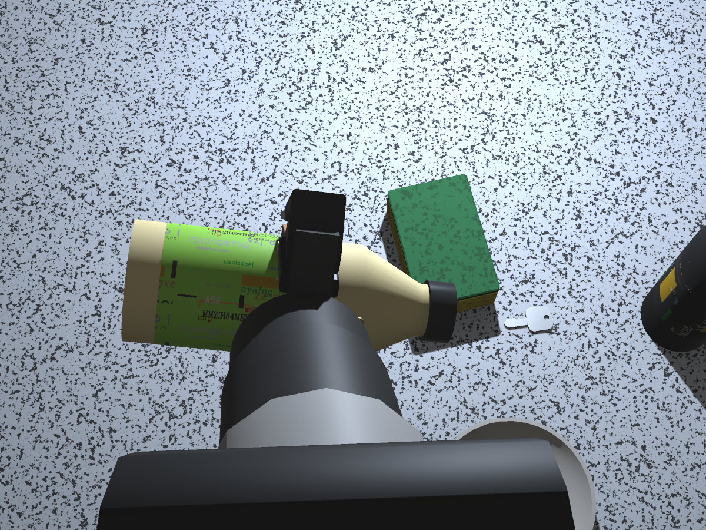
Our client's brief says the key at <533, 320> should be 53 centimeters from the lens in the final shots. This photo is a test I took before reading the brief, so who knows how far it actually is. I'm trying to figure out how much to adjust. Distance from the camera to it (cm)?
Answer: around 87.3 centimeters
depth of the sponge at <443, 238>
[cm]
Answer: around 85.8 centimeters
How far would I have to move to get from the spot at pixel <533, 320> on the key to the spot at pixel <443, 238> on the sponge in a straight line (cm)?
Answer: around 10 centimeters
